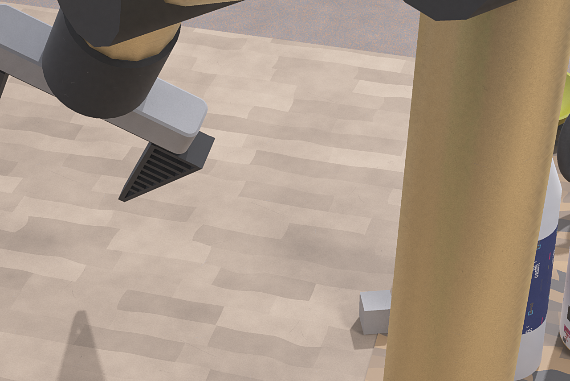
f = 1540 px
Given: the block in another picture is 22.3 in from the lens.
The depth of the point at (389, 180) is 48.3 in.
